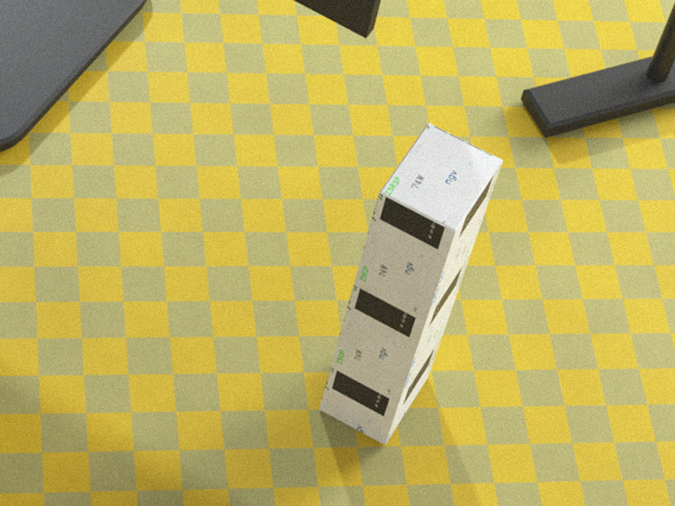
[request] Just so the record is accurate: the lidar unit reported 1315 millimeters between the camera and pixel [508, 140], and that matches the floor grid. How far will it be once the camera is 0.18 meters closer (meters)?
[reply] It works out to 1.135 meters.
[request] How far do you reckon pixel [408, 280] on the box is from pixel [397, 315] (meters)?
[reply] I get 0.03 meters.
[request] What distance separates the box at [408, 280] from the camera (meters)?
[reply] 1.06 meters from the camera.
